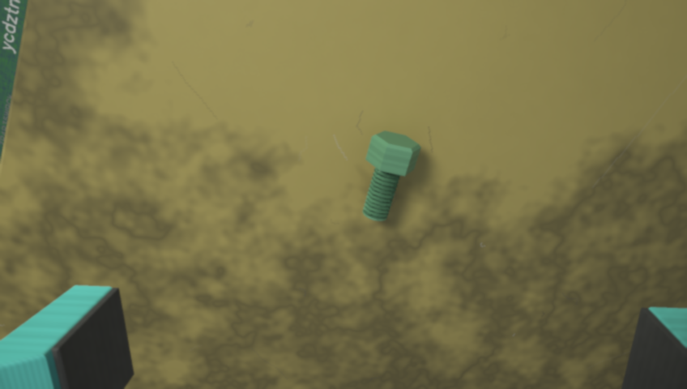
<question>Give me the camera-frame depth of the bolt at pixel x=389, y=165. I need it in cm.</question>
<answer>Roughly 19.3 centimetres.</answer>
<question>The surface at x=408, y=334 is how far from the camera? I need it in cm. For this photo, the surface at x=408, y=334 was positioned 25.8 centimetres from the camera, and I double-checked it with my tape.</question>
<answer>25.8 centimetres.</answer>
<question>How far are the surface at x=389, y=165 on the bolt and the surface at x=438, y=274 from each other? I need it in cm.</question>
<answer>Roughly 7.7 centimetres.</answer>
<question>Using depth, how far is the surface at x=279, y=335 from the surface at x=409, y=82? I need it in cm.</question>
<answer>Roughly 15 centimetres.</answer>
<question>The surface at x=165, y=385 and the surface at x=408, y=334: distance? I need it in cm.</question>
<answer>Roughly 14.2 centimetres.</answer>
